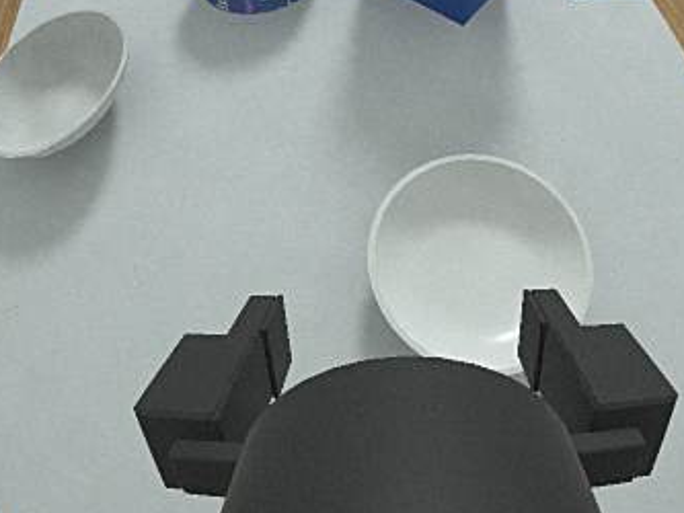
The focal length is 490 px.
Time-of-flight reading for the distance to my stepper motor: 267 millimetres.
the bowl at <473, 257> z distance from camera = 238 millimetres
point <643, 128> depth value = 270 millimetres
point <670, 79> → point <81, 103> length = 401 millimetres
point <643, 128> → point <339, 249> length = 212 millimetres
